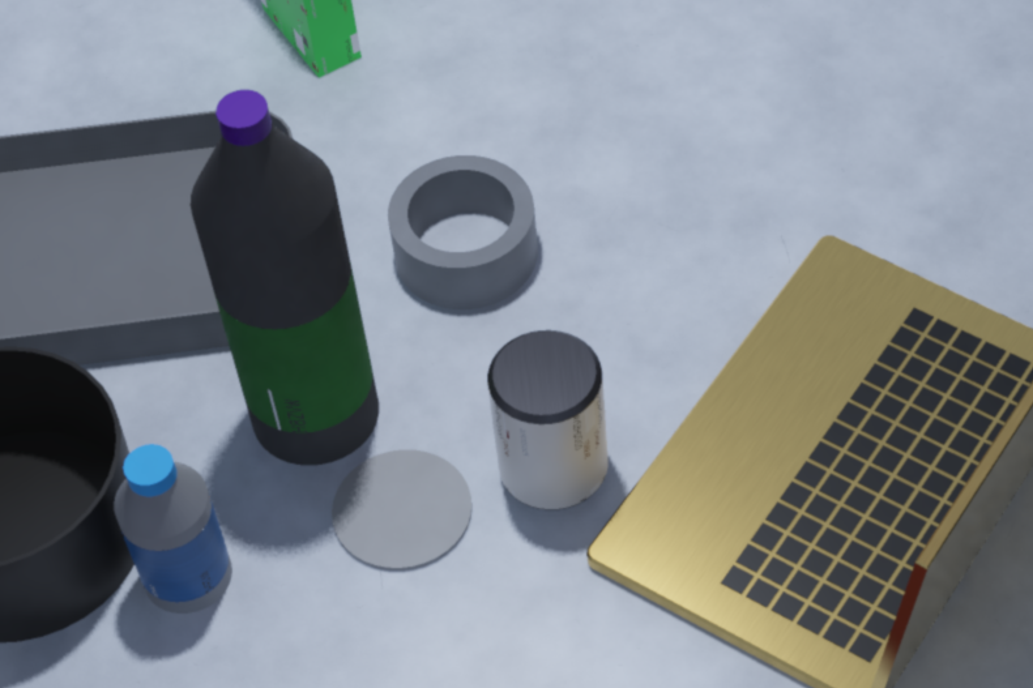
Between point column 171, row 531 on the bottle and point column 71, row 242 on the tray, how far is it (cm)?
34
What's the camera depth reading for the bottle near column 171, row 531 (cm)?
142
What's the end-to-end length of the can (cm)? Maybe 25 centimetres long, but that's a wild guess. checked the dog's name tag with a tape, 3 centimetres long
12
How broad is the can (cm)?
7
